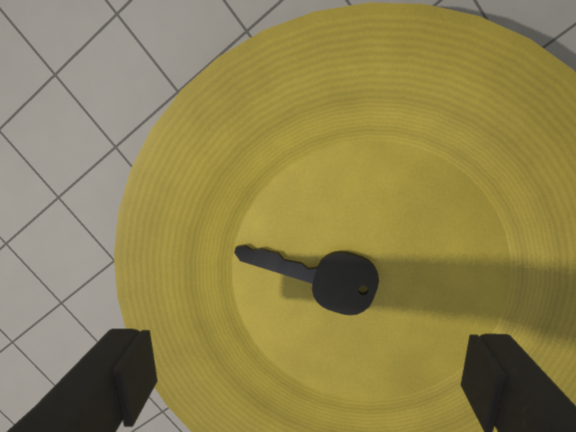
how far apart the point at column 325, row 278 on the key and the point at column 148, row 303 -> 7 cm.
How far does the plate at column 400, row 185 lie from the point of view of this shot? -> 13 cm.
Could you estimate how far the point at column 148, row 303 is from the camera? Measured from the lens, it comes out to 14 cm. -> 14 cm.
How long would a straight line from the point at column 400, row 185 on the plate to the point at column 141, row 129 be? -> 10 cm.
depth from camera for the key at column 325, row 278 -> 14 cm.
